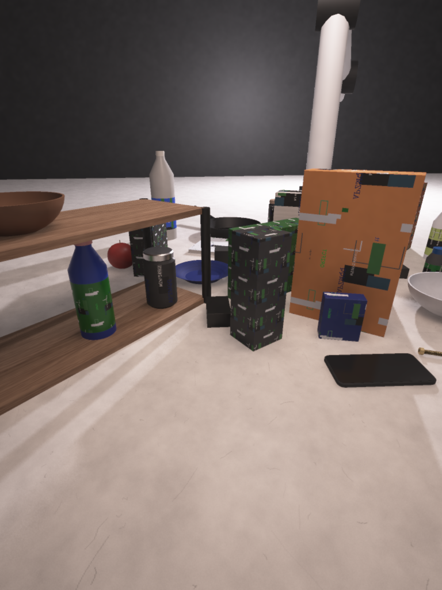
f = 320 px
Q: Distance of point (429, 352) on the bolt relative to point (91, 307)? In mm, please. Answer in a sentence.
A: From point (429, 352) on the bolt to point (91, 307) it is 585 mm.
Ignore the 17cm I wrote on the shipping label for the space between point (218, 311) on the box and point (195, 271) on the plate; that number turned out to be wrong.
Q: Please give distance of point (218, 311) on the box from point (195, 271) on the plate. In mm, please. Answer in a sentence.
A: Point (218, 311) on the box and point (195, 271) on the plate are 308 mm apart.
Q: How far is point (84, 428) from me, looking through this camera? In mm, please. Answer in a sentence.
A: Seen from the camera, point (84, 428) lies at a depth of 411 mm.
